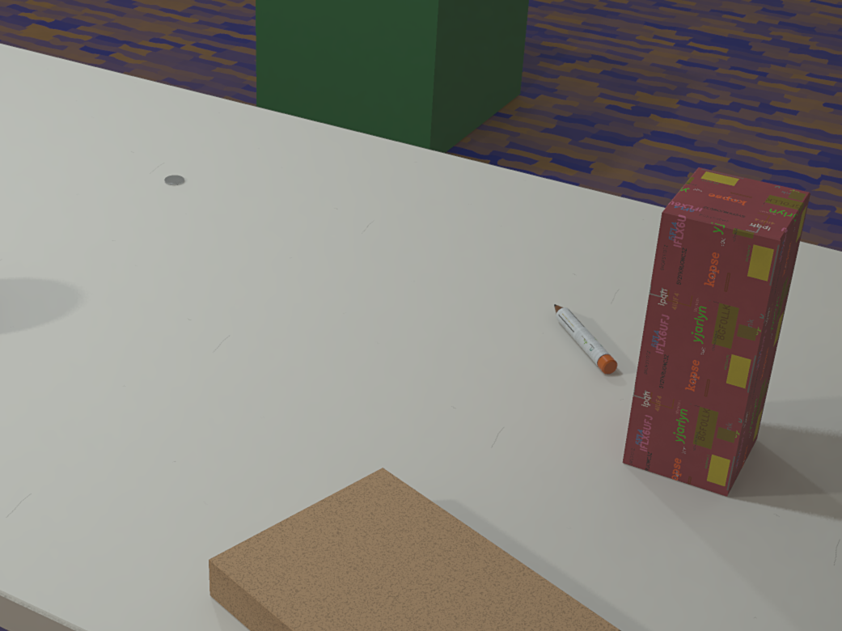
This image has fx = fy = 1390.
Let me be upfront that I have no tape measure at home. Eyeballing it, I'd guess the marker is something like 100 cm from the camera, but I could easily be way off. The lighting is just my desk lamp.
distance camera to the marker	103.3 cm
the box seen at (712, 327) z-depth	84.2 cm
